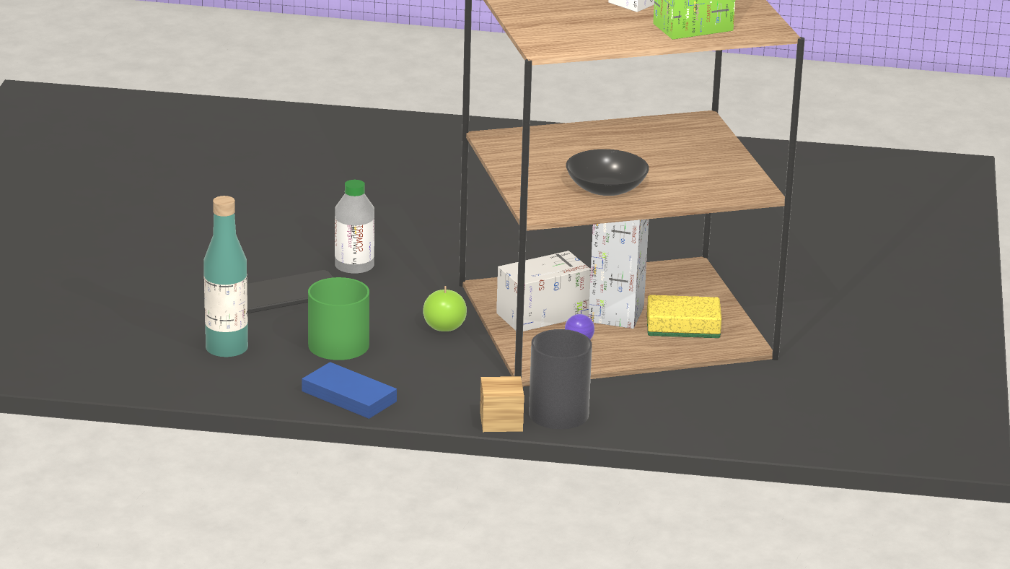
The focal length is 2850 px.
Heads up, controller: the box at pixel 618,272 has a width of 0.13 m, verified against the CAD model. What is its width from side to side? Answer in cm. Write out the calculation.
Physical span ≈ 13.0 cm (as stated)
No estimate is needed, so the answer is 13.0 cm.
